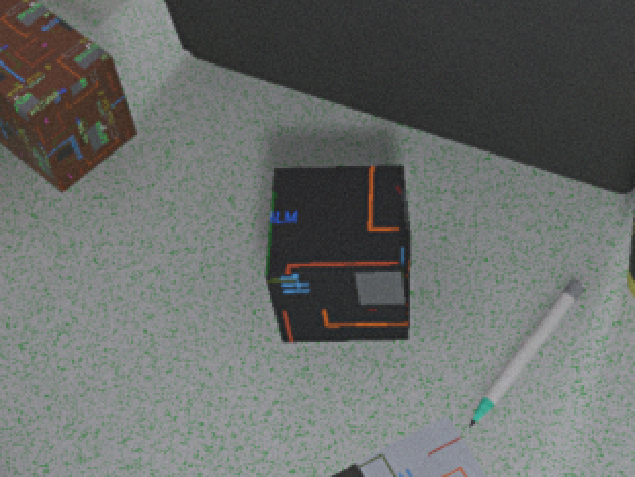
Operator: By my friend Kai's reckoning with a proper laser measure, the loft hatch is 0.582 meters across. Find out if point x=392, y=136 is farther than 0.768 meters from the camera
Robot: yes
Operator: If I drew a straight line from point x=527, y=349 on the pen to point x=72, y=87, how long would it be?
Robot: approx. 0.309 meters
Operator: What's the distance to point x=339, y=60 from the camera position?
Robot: approx. 0.884 meters
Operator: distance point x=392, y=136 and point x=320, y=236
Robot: approx. 0.149 meters
